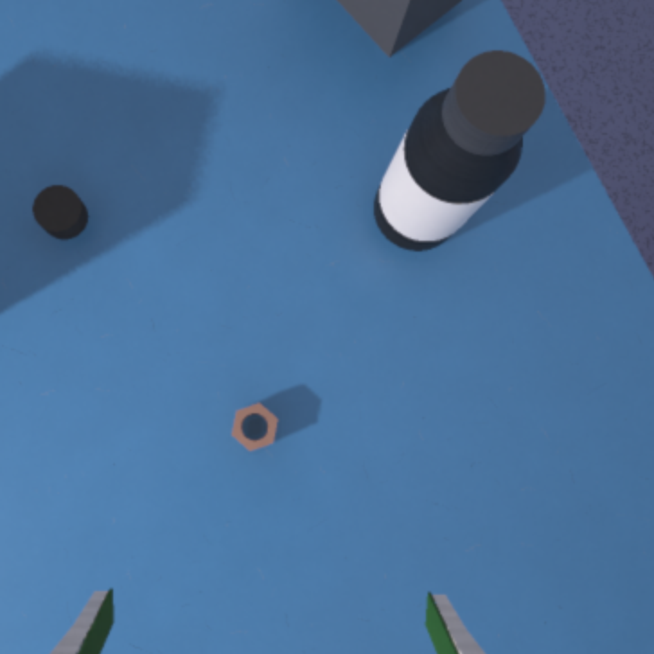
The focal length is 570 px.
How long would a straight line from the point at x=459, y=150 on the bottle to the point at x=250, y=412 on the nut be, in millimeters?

136mm

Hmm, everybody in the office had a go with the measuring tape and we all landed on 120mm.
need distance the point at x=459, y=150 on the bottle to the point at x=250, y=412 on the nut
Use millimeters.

120mm

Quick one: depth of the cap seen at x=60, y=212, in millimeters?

227mm

